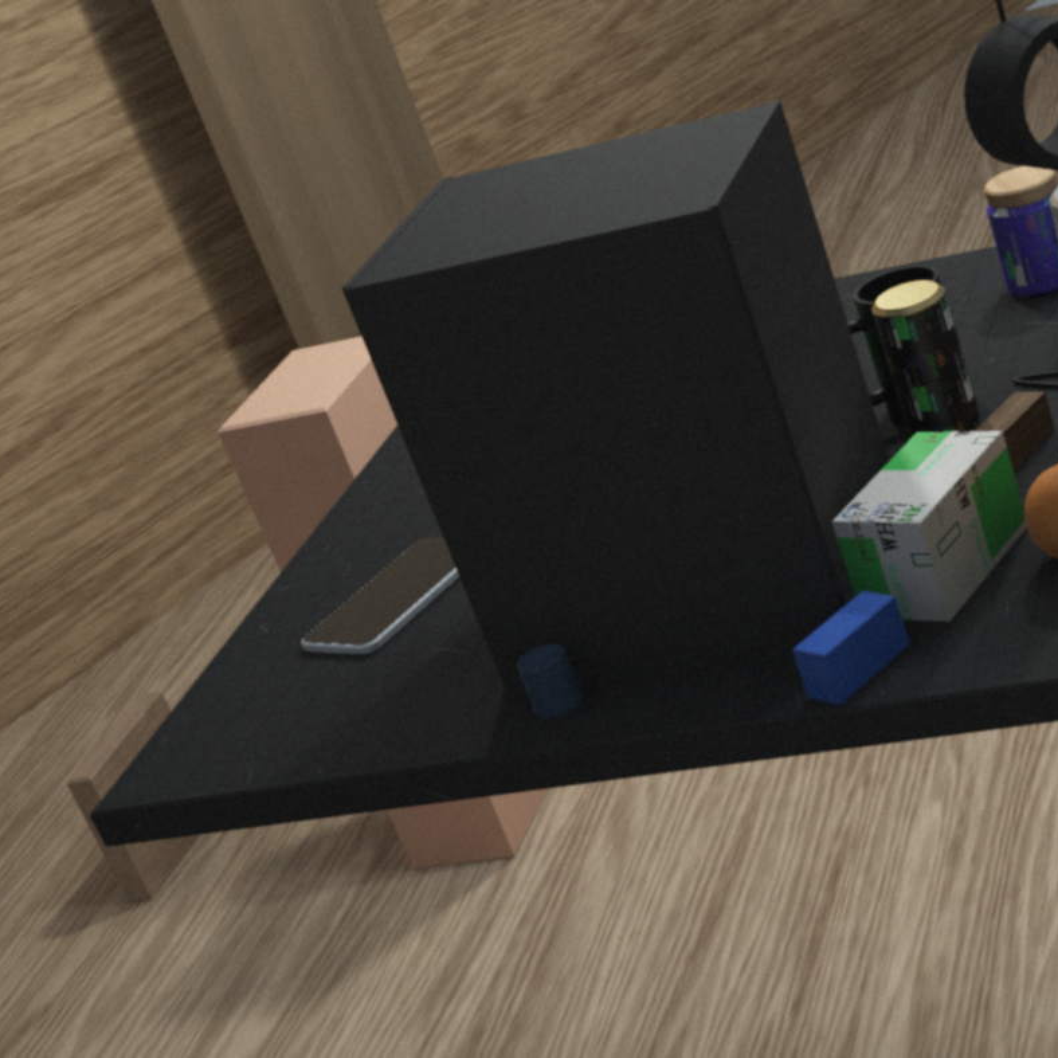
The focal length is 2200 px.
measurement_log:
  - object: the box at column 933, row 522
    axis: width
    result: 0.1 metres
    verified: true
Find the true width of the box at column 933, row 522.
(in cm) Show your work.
Physical span = 10.0 cm (as stated)
So the width is 10.0 cm.
